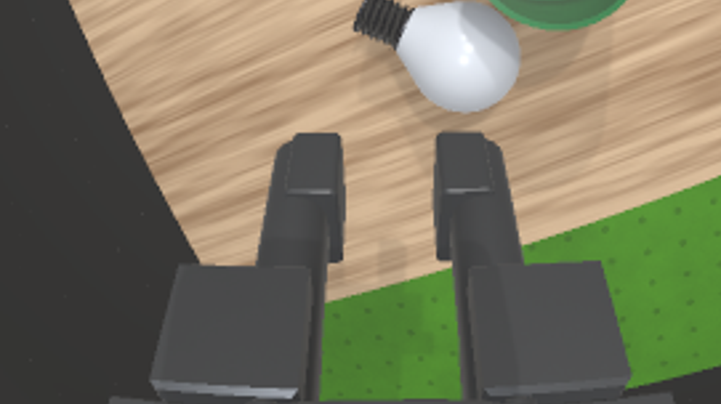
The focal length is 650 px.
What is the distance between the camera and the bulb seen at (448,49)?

30.7 cm

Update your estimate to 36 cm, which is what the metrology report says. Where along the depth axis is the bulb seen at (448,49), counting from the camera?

36 cm

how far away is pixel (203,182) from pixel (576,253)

29.5 cm

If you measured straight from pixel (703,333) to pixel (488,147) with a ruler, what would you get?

42.5 cm

